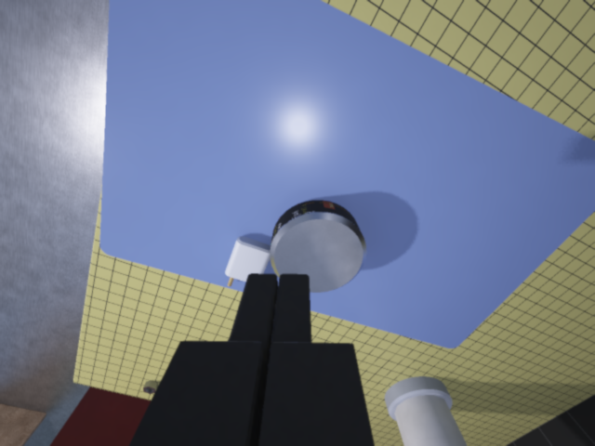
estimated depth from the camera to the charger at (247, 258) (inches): 9.7
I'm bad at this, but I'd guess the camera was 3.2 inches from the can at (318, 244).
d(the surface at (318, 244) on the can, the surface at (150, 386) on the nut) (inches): 12.9
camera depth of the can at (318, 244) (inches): 8.4
